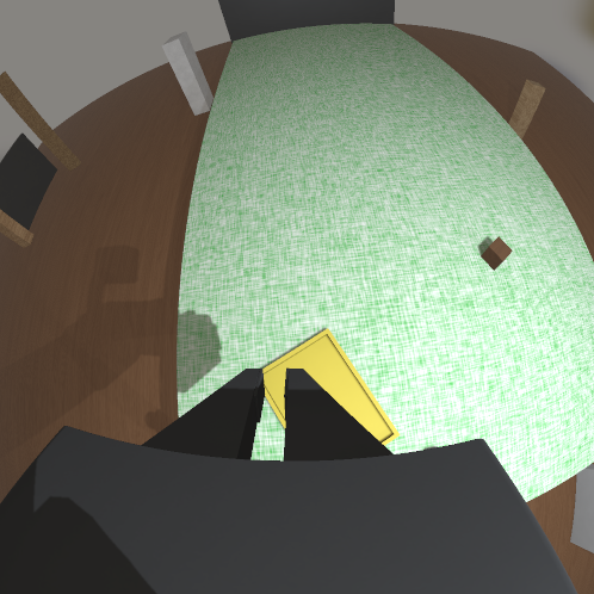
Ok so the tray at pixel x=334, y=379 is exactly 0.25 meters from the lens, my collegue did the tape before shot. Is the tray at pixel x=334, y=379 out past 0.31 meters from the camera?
Nope
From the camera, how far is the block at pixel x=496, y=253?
Around 0.25 meters
